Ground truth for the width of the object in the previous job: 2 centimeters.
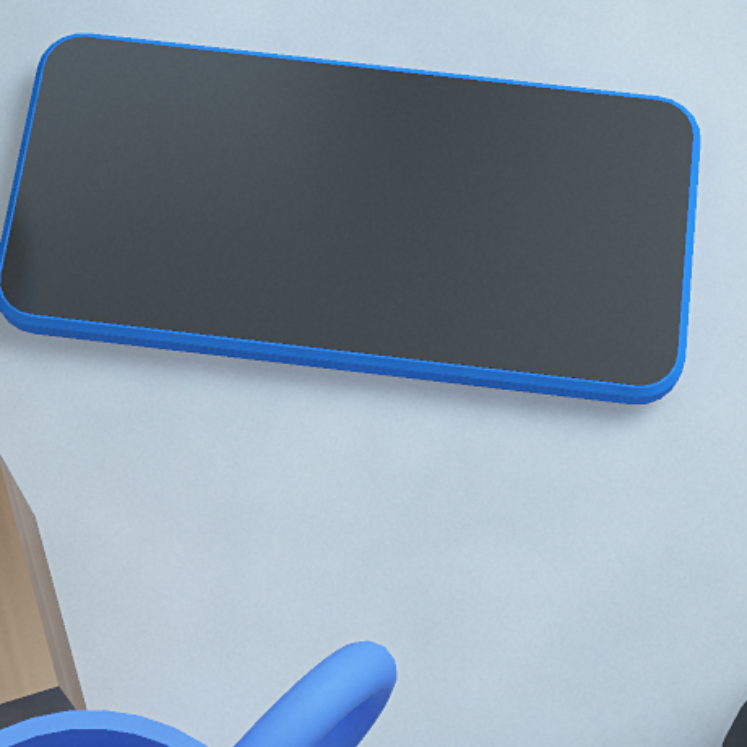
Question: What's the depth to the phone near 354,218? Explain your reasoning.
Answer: Actual size ≈ 15.1 cm
Opposite edges: (15, 176), (692, 255)
Size in pixels = √((692 − 15)² + (255 − 176)²) = 682 px
Focal length ≈ 1870 px
Distance from the camera = focal length × actual size ÷ size in pixels = 1870 × 15.1 ÷ 682 = 41.4 cm
